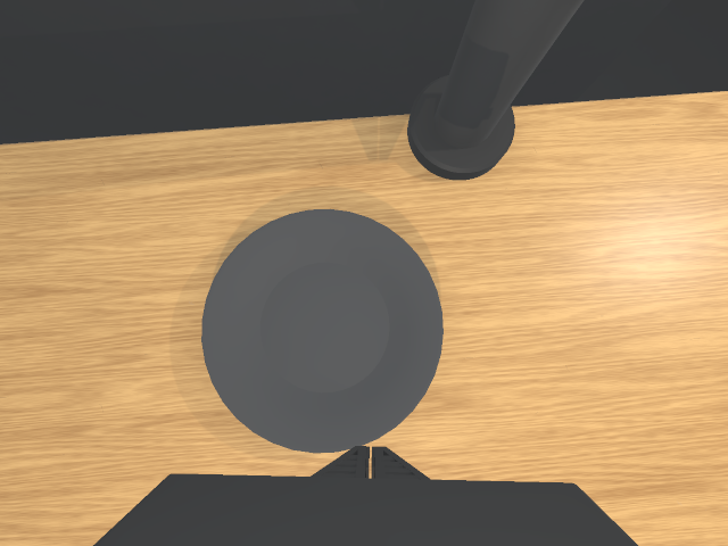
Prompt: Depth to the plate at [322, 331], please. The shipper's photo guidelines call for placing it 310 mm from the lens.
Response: Approximately 326 mm.

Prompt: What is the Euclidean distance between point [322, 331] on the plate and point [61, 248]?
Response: Approximately 234 mm.

